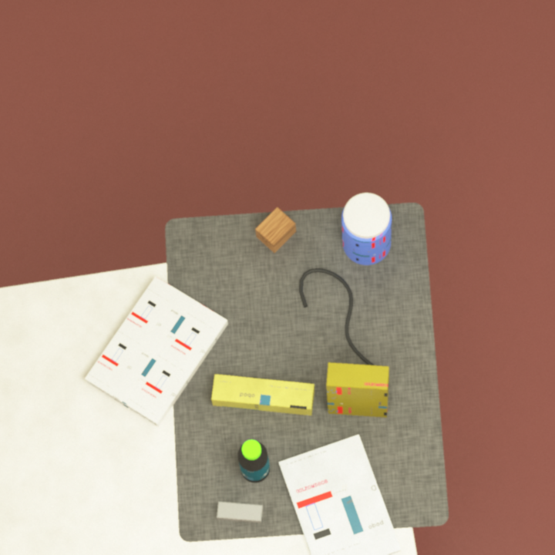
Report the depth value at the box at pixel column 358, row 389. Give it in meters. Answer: 3.79
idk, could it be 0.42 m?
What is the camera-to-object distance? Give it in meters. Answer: 3.79
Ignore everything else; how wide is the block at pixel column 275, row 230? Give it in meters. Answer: 0.06
